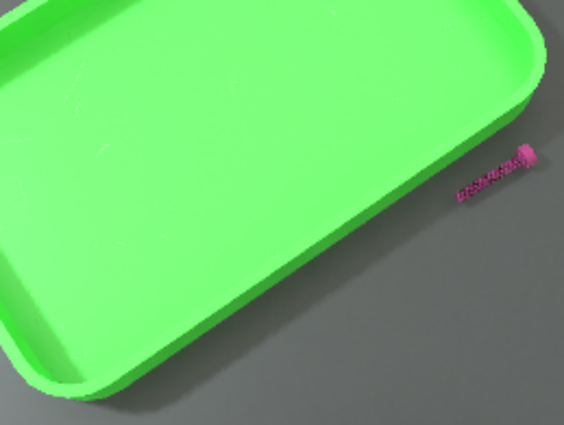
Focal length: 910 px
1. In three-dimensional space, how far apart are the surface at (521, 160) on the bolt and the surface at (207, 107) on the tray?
Approx. 0.082 m.
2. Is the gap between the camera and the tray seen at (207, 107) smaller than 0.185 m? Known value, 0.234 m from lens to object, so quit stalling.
No.
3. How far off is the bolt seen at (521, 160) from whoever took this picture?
Approx. 0.225 m.
